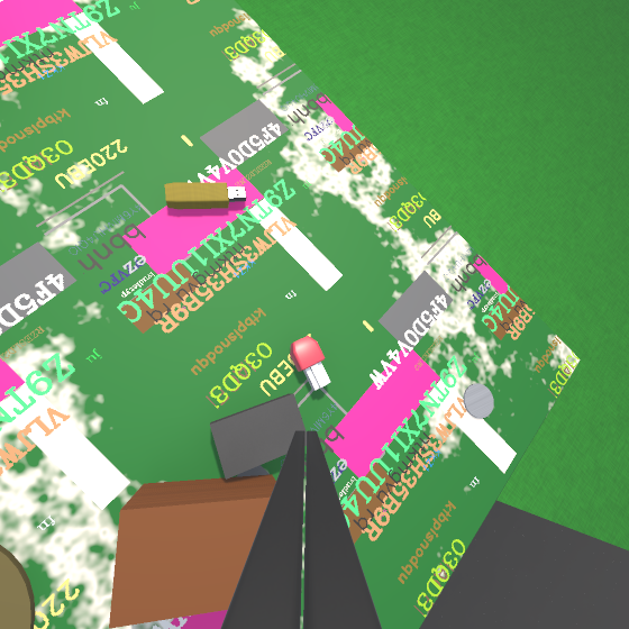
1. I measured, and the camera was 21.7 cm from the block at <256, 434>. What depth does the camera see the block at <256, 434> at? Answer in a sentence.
I'll go with the given 21.7 cm.
